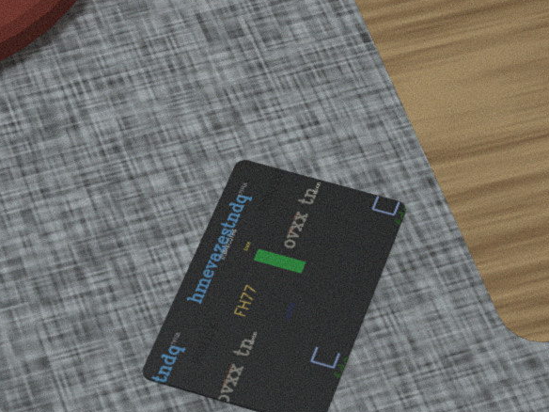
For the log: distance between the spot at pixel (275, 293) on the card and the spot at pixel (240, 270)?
Roughly 1.3 centimetres in a straight line.
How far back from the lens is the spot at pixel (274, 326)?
That's 72.5 centimetres.
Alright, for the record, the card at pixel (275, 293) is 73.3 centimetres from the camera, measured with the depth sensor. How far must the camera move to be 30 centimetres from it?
That would be 43.3 centimetres.
